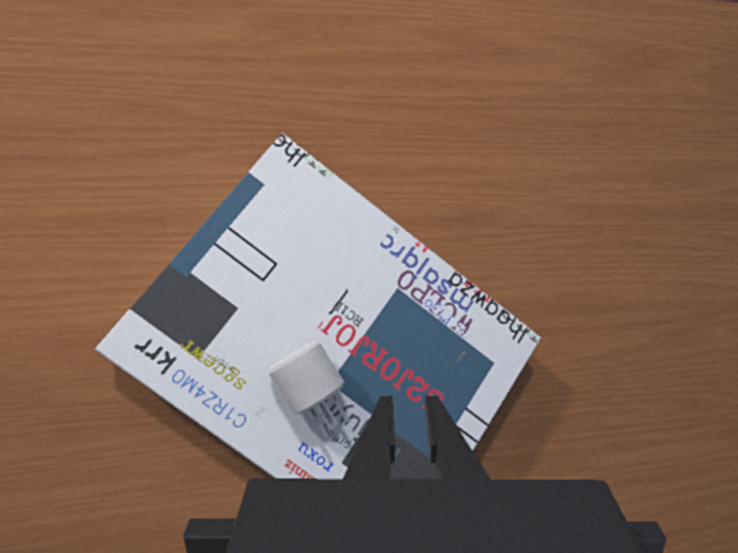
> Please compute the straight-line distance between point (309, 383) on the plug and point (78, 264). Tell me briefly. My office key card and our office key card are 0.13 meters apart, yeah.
Around 0.159 meters, point to point.
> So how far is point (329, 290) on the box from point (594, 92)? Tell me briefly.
Estimated: 0.269 meters.
